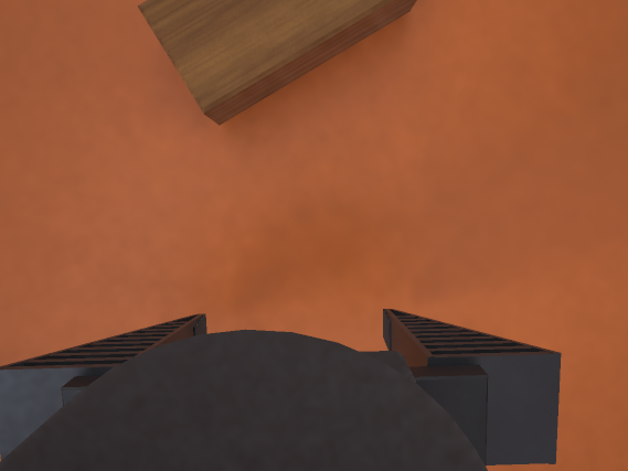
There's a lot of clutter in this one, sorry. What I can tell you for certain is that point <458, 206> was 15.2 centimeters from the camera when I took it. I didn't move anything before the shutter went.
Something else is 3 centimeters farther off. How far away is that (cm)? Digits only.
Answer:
18.2
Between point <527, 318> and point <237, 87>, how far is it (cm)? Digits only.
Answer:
13.4
